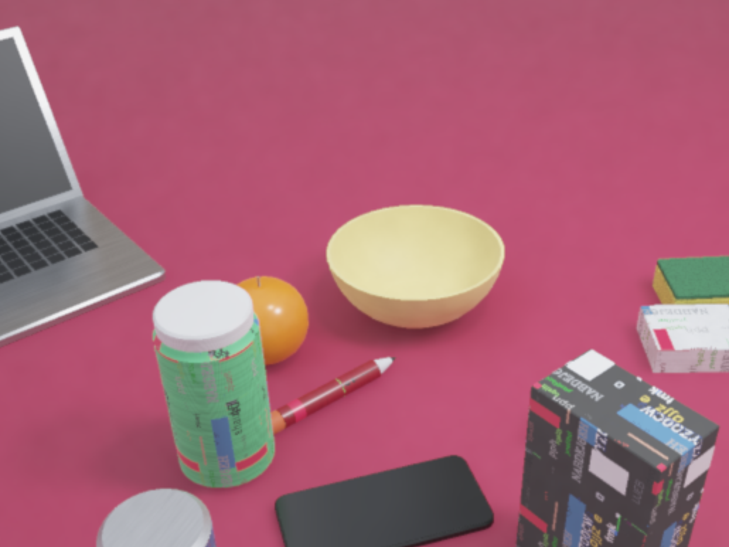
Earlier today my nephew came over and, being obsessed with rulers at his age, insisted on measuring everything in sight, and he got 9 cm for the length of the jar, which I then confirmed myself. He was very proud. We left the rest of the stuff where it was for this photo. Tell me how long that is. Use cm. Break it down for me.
Physical size = 9.0 cm (from the question)
So the length is 9.0 cm.
